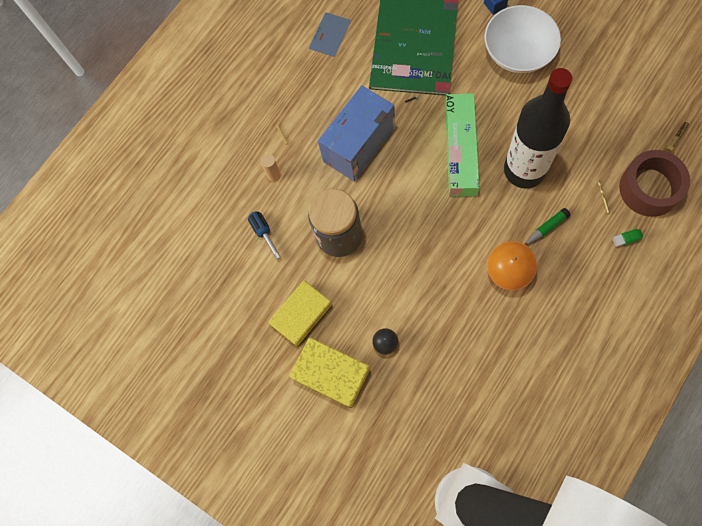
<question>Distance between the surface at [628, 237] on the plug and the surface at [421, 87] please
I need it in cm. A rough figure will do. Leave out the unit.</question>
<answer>46</answer>
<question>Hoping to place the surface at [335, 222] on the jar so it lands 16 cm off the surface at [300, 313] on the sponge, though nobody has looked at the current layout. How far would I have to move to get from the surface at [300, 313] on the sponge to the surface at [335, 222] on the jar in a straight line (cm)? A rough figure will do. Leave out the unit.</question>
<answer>17</answer>
